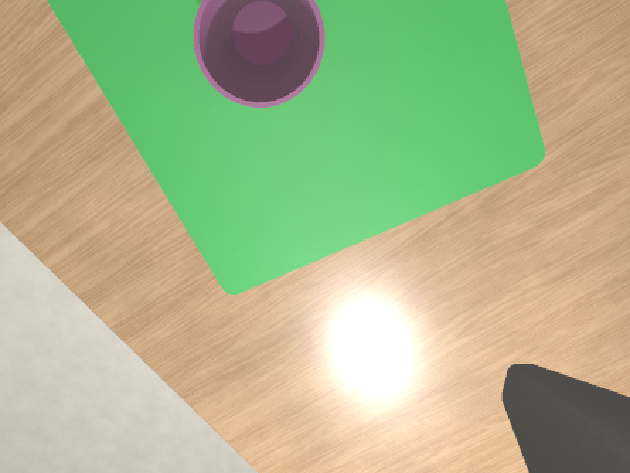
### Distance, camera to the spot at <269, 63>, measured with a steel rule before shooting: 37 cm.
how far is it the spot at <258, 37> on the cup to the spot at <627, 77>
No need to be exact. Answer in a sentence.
The spot at <258, 37> on the cup and the spot at <627, 77> are 29 cm apart.

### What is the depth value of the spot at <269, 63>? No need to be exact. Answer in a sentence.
The range from the camera to the spot at <269, 63> is 37 cm.

